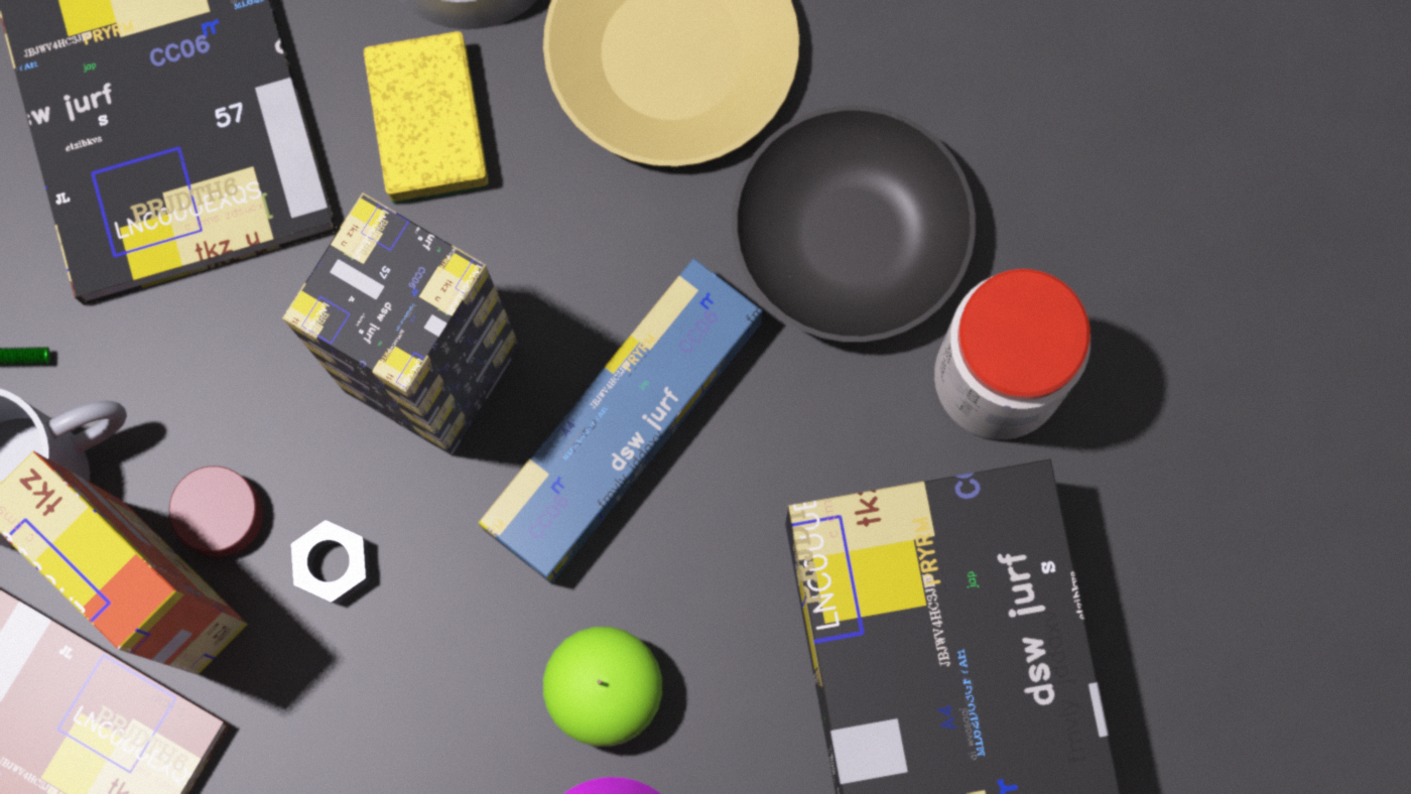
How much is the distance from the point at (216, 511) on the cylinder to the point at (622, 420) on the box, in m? Close to 0.23 m.
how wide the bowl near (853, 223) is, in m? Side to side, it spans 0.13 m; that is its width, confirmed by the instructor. According to the information above, 0.13 m.
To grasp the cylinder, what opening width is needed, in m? 0.05 m wide.
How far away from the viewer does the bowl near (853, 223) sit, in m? That's 1.35 m.
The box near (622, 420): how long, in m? 0.18 m.
